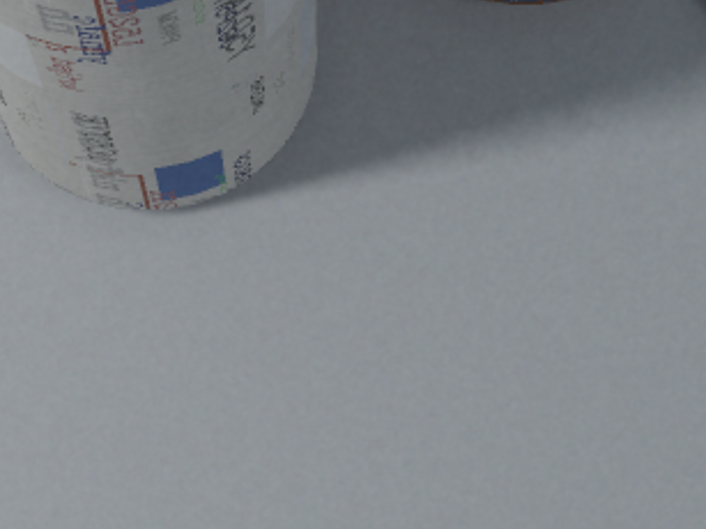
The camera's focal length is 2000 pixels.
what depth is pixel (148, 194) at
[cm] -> approximately 37.9cm
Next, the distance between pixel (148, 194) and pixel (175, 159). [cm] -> approximately 1.8cm
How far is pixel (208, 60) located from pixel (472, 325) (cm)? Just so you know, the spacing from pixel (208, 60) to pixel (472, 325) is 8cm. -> 8cm
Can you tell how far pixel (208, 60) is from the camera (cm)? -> approximately 30.1cm
